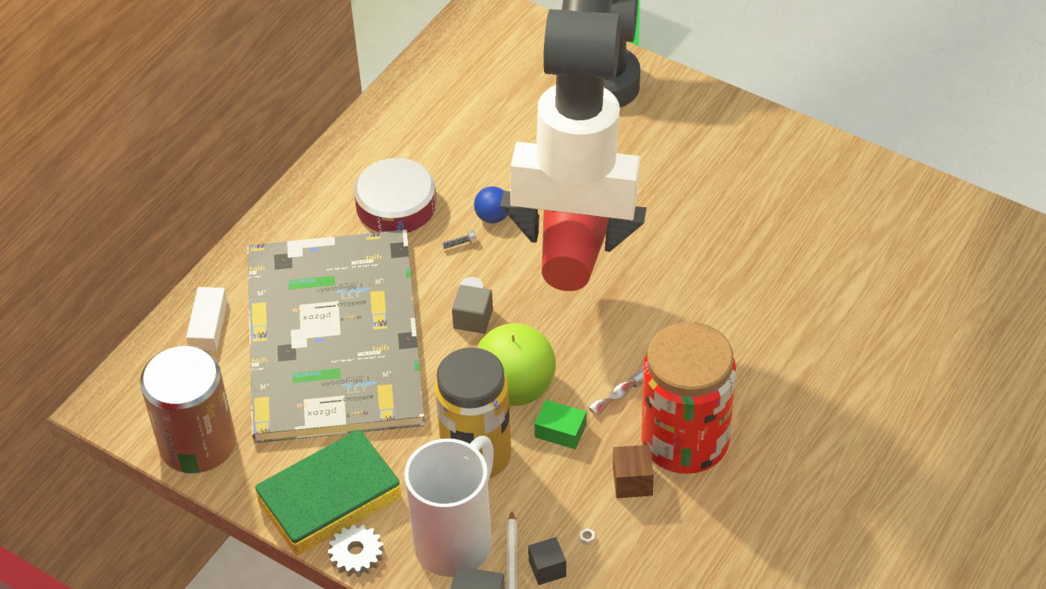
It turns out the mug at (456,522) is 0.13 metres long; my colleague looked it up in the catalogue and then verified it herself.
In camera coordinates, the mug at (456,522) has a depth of 1.74 metres.
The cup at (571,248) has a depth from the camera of 1.9 metres.
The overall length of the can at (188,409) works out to 0.13 metres.
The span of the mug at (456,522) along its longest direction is 0.13 metres.
